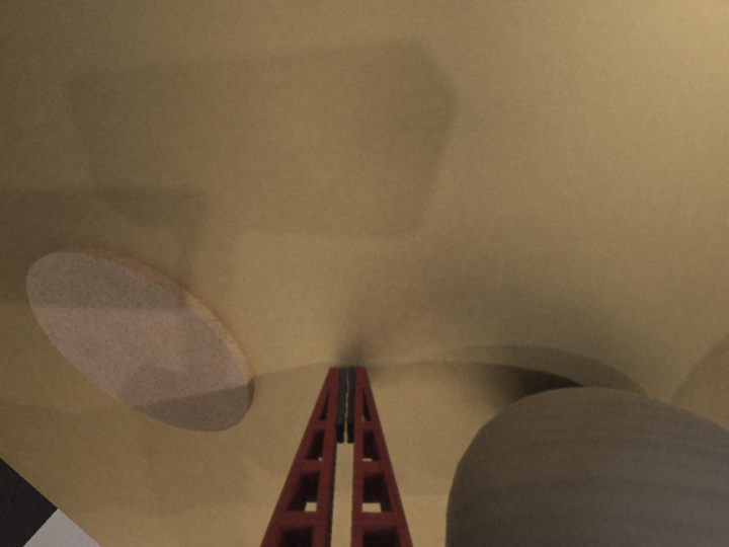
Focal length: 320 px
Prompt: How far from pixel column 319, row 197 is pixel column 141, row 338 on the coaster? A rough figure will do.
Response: 9 cm.

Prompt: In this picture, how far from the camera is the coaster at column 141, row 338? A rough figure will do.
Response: 12 cm.

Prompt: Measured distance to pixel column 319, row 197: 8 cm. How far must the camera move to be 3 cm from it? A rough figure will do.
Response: 5 cm.

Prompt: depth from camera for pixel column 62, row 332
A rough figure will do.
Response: 14 cm.

